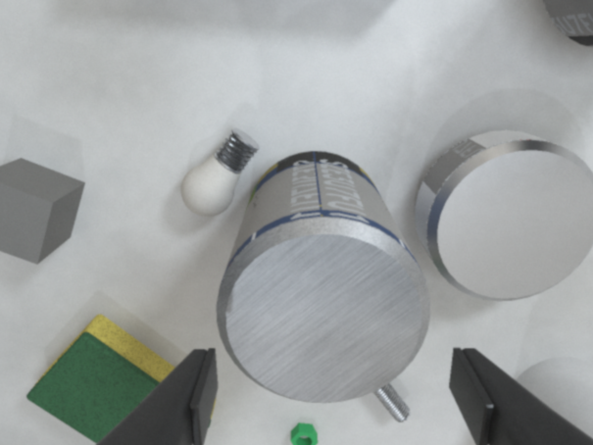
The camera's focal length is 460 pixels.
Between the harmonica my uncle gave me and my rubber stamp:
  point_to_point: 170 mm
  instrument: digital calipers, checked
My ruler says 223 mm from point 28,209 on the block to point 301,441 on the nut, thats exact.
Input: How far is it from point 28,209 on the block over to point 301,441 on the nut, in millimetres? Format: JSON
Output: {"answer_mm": 223}
